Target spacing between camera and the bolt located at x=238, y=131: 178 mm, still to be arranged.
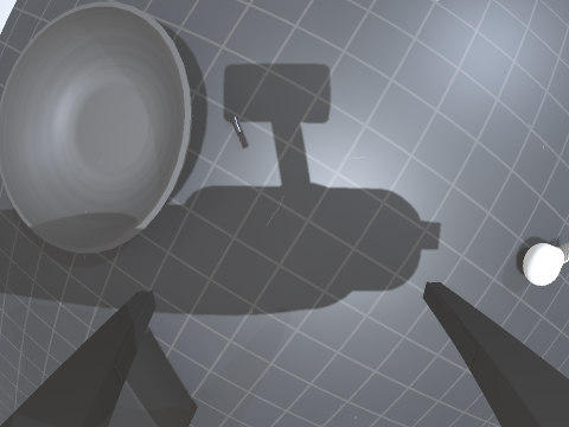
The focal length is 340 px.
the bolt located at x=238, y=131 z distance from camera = 183 mm
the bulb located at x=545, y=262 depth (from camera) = 162 mm
